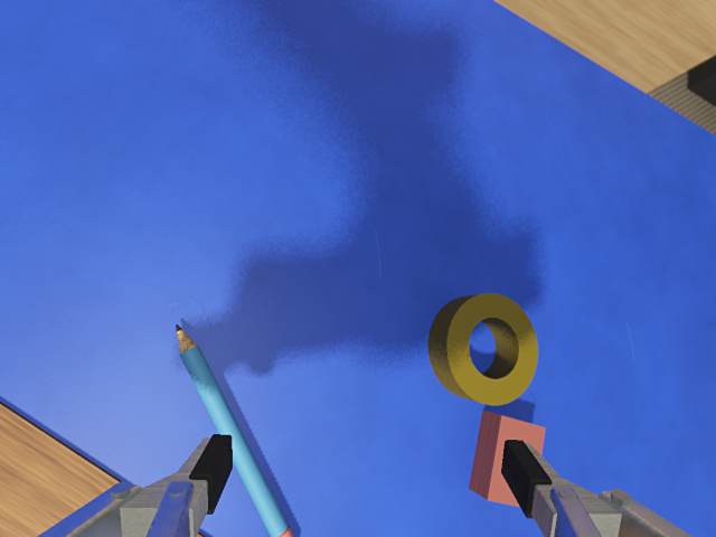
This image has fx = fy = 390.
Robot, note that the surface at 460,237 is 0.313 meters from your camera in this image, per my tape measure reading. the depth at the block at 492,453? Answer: 0.272 meters
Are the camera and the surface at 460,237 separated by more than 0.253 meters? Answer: yep
